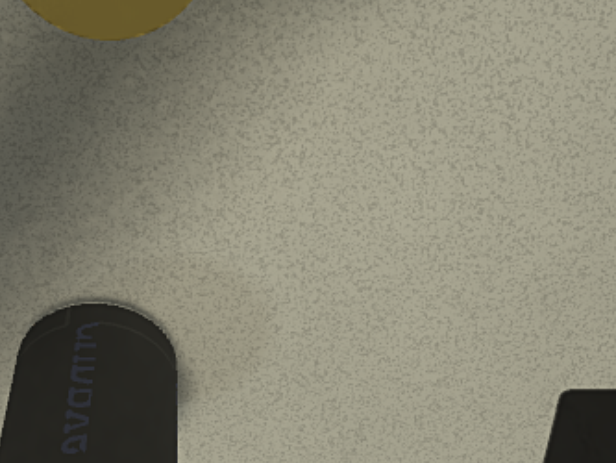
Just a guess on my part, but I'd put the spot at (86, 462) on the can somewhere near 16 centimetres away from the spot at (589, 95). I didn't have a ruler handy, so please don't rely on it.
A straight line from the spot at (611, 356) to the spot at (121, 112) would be 23.5 centimetres long.
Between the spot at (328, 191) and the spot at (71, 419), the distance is 12.7 centimetres.
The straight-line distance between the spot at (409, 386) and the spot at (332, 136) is 12.9 centimetres.
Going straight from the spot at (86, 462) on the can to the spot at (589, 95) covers 21.8 centimetres.
